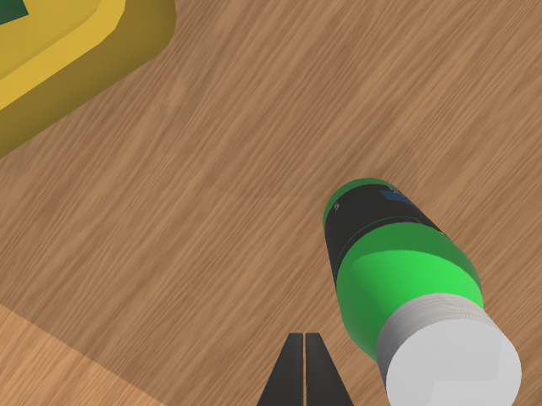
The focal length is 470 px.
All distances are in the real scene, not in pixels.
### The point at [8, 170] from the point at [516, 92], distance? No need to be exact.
24 centimetres

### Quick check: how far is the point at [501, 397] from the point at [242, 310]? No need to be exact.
15 centimetres

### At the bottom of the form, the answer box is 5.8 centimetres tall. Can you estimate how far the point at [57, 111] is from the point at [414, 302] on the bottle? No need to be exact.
17 centimetres

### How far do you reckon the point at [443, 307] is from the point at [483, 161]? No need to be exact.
13 centimetres

